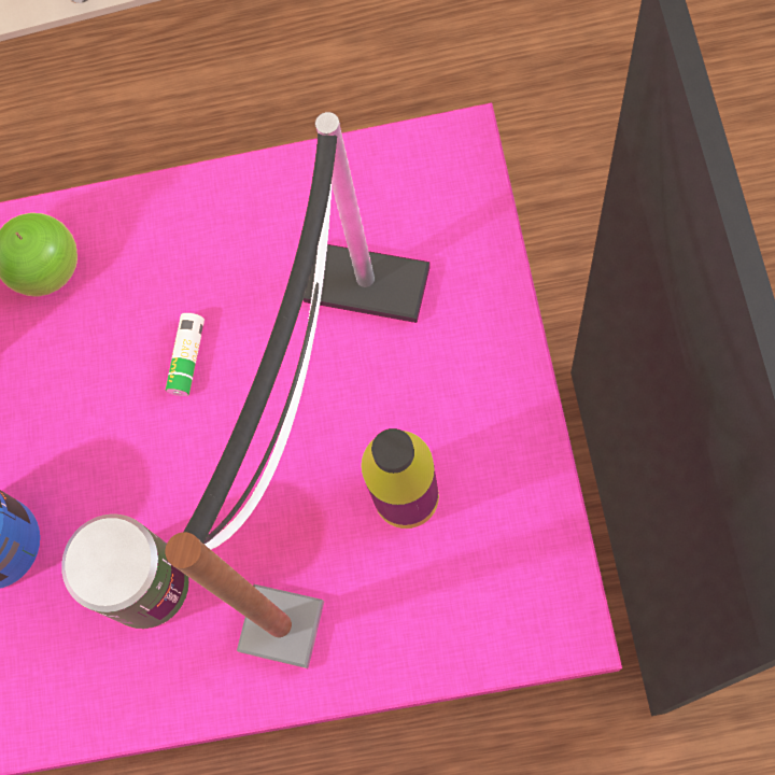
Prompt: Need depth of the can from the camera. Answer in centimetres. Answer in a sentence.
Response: The range from the camera to the can is 91.9 cm.

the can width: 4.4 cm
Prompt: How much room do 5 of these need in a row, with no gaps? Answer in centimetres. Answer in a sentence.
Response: That would be 22 cm.

